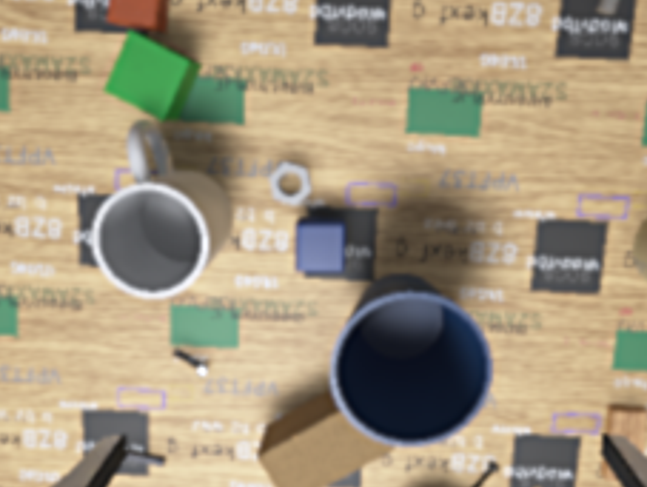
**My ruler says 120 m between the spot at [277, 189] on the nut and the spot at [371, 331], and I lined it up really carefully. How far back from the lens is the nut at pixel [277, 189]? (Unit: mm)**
510 millimetres

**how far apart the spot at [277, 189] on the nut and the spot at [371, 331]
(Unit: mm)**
I think there's been a mix-up: it looks like 120 millimetres, not 120 m.

